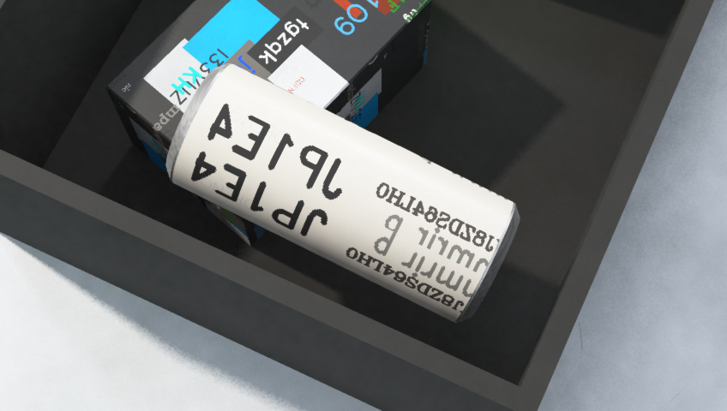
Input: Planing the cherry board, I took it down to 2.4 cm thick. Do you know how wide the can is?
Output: 5.2 cm.
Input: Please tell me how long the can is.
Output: 13.3 cm.
